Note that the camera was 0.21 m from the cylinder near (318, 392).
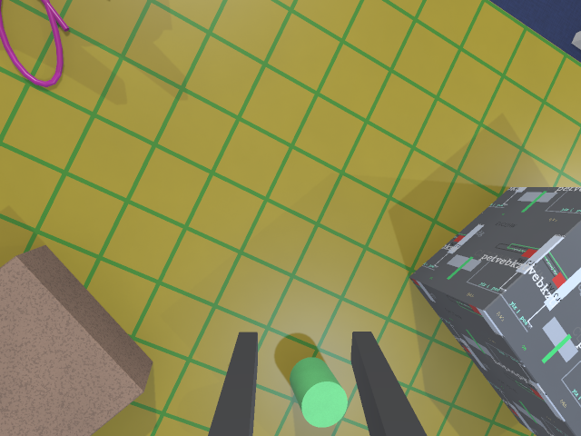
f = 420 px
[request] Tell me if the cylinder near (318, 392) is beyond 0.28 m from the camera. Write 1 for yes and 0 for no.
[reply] 0
